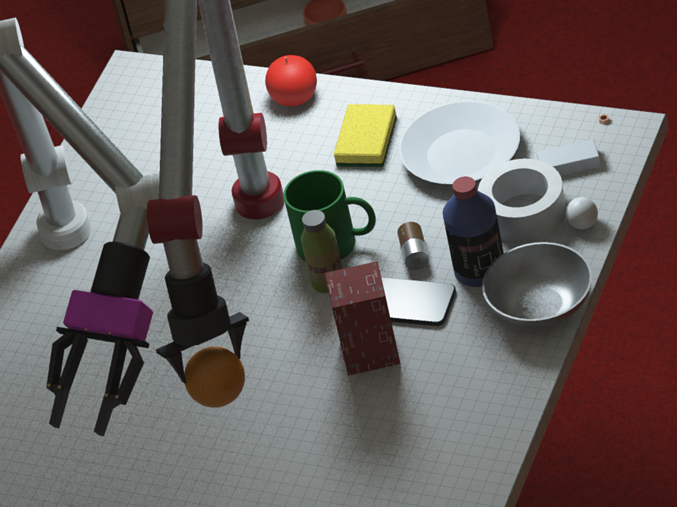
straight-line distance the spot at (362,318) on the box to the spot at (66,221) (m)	0.52
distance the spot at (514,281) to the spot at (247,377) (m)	0.37
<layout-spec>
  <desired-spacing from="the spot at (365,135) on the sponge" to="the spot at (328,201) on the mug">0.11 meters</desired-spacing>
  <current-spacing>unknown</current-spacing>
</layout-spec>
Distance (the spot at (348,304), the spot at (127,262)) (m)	0.29
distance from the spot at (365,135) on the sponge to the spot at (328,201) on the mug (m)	0.15
